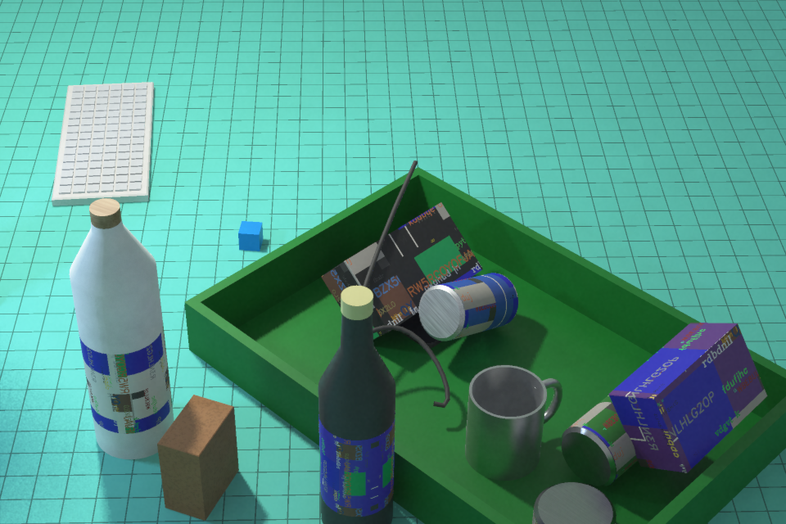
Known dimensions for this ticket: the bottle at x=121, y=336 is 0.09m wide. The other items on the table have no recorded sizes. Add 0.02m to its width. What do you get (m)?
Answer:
0.11m
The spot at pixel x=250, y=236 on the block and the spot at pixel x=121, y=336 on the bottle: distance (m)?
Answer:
approx. 0.44m
